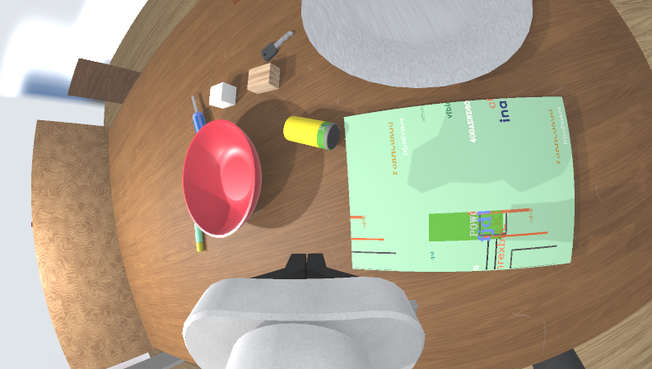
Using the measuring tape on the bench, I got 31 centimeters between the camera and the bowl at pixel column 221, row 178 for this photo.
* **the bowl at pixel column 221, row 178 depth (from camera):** 31 centimeters
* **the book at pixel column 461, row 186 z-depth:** 17.9 centimeters
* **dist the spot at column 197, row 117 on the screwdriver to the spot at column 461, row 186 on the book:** 34 centimeters
